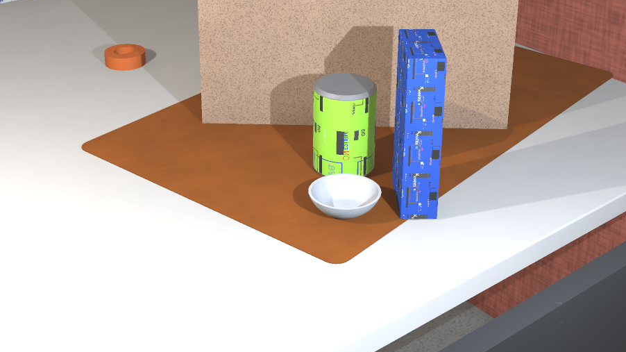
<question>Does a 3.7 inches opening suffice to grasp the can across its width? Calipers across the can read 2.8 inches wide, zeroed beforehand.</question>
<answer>yes</answer>
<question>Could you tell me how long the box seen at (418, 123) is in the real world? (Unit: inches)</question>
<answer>8.1</answer>
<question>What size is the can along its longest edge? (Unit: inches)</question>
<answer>4.6</answer>
